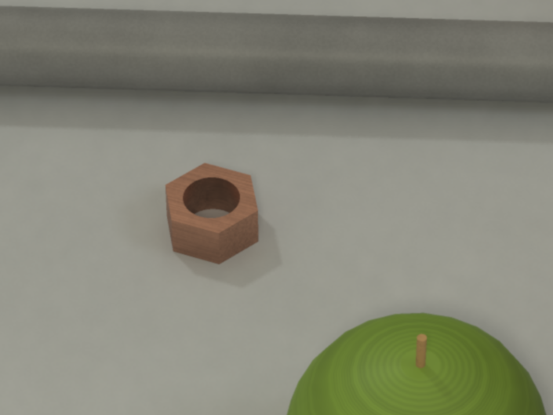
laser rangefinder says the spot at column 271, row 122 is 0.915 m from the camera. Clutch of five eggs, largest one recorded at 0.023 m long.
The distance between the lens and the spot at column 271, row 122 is 0.915 m.
